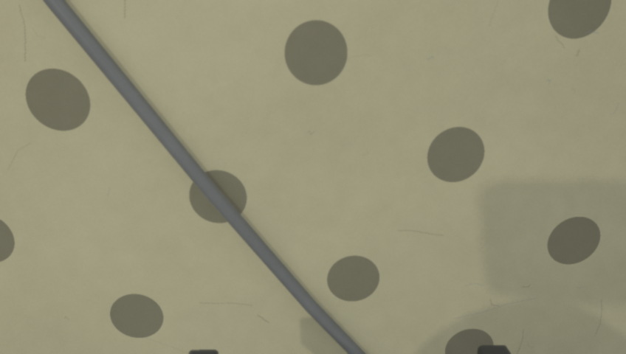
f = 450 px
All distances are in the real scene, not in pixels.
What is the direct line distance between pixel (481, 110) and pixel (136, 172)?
Somewhere around 10.7 cm.

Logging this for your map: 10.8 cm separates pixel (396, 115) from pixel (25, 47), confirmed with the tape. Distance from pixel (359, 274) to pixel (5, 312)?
It comes to 12.2 cm.

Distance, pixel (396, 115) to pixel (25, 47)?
10.8 cm

